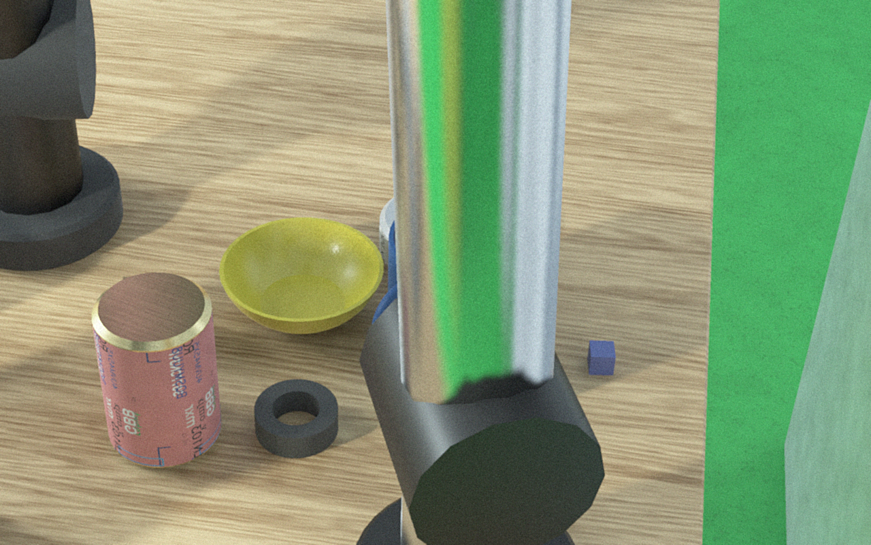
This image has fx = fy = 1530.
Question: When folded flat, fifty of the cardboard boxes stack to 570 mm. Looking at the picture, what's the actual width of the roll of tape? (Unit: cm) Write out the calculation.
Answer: Distance from the camera ≈ 100.9 cm
Edge pixels: (254, 418), (337, 418)
Span in the image = 337 − 254 = 83 px
Physical span = distance from the camera × span in the image ÷ focal length = 100.9 × 83 ÷ 1530 = 5.5 cm
